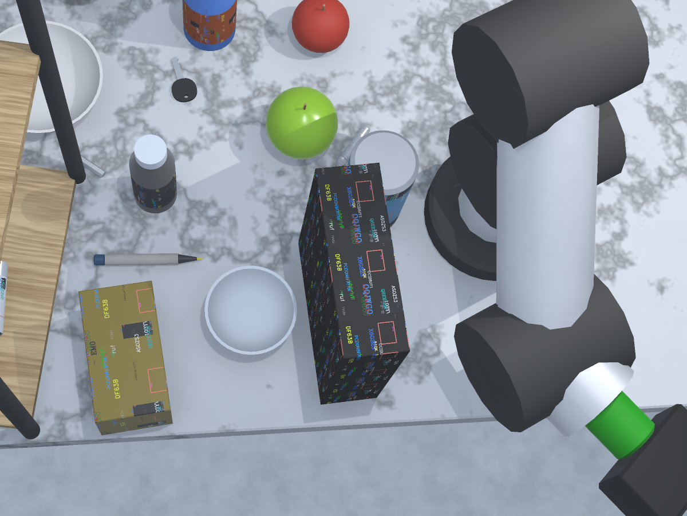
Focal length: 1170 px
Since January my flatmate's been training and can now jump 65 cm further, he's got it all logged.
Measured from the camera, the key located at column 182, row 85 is 123.1 cm away.
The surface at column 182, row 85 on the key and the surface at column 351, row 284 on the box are 37.2 cm apart.
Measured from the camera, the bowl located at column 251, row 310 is 116.3 cm away.
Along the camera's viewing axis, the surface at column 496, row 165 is 100.2 cm out.
